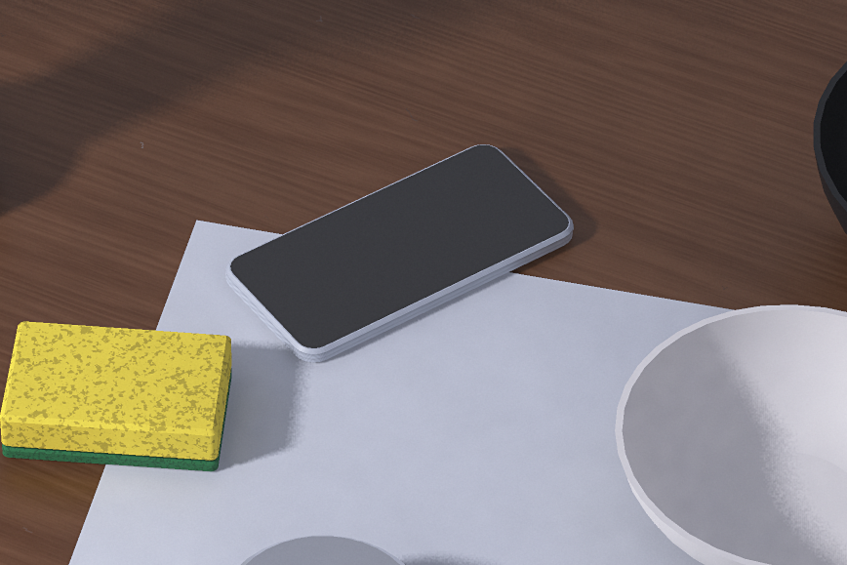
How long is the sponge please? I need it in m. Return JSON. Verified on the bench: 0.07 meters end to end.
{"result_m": 0.07}

